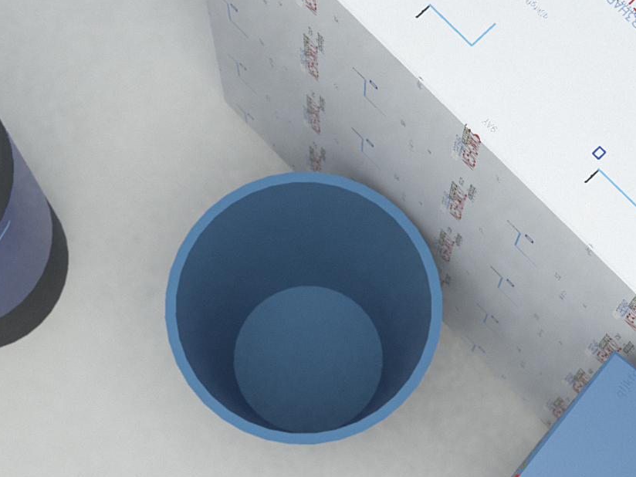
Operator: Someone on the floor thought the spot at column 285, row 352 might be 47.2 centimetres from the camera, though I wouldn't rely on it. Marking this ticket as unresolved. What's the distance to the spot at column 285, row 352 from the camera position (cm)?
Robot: It's 64.5 cm away.
